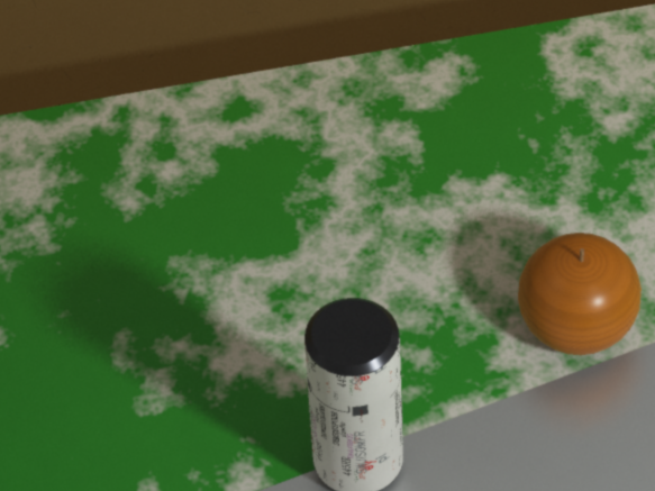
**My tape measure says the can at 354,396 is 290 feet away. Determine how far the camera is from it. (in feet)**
Roughly 5.3 feet. The 290 feet figure must have the wrong number or unit.

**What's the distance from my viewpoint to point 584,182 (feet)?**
Looks like 6.1 feet.

